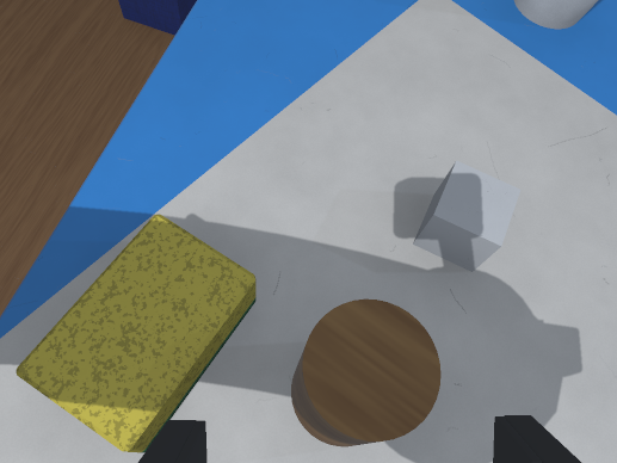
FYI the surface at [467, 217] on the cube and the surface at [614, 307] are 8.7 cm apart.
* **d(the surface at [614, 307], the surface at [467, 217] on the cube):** 8.7 cm
